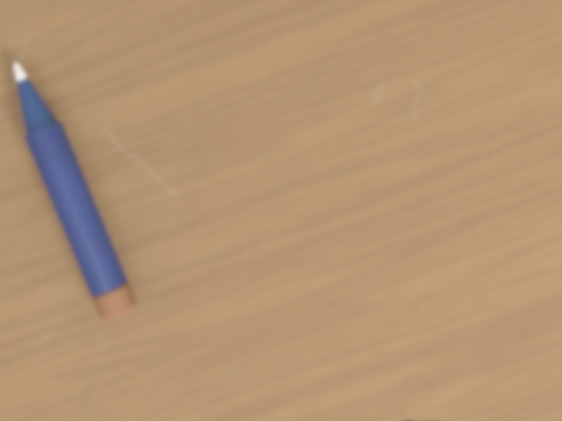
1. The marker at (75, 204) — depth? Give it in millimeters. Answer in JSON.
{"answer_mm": 357}
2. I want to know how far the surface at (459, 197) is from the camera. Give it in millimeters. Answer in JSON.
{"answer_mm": 395}
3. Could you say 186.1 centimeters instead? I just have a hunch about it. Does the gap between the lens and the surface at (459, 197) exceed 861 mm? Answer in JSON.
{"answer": false}
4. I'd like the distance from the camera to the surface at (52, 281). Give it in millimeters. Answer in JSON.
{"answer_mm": 376}
